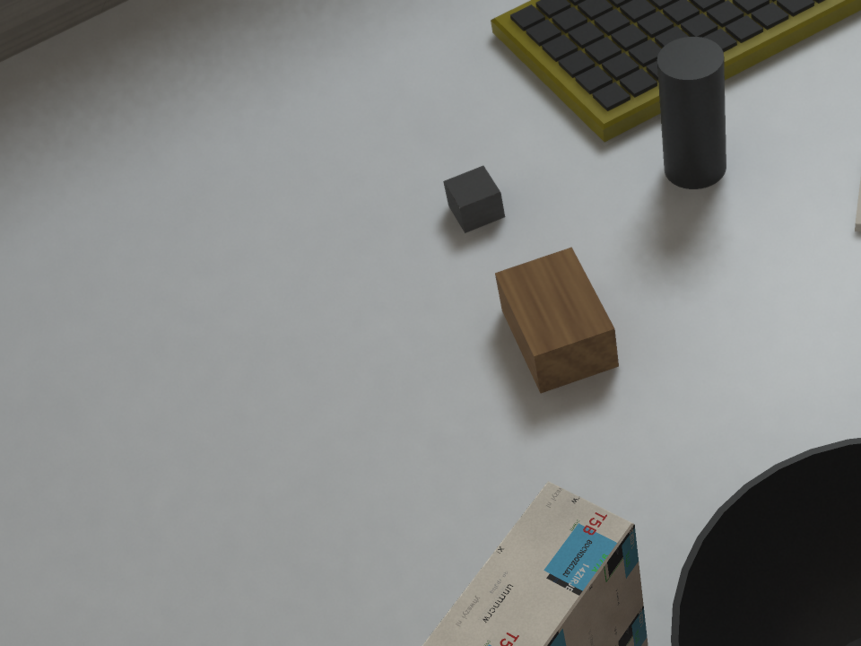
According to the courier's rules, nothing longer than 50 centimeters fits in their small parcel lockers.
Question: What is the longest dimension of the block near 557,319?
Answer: roughly 6.8 centimeters

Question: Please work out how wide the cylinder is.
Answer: roughly 3.5 centimeters

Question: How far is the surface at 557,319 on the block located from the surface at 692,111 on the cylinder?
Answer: roughly 14.1 centimeters

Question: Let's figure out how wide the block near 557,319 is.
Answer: roughly 4.7 centimeters

